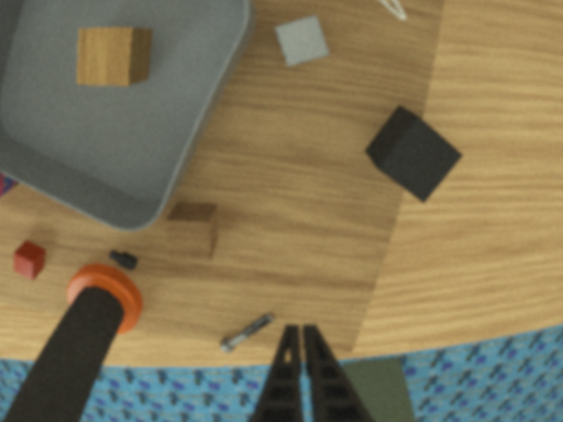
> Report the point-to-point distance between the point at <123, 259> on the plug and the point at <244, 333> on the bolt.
15 cm
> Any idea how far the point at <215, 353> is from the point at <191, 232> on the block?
19.2 cm
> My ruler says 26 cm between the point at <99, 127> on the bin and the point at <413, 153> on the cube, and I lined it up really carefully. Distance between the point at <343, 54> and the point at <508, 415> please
271.8 cm
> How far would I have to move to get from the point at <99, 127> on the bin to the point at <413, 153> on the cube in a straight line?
26 cm
